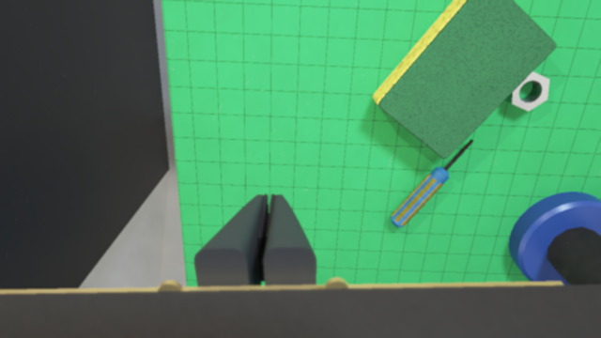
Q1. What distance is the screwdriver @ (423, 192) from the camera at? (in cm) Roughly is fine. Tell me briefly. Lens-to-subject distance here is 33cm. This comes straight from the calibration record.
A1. In camera coordinates, the screwdriver @ (423, 192) has a depth of 33cm.

